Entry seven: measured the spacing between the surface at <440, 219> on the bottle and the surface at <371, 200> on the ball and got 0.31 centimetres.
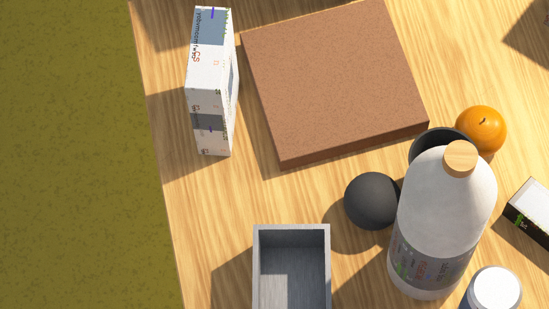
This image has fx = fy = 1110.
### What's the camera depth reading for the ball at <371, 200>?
Somewhere near 121.7 centimetres.

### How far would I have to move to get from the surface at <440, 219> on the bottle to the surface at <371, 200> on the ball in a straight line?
It looks closer to 20.5 centimetres, so I'd double-check that 0.31 centimetres.

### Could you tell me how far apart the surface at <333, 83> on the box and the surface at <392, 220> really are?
I get 18.5 centimetres.

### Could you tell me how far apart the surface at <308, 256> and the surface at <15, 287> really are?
Estimated: 103.6 centimetres.

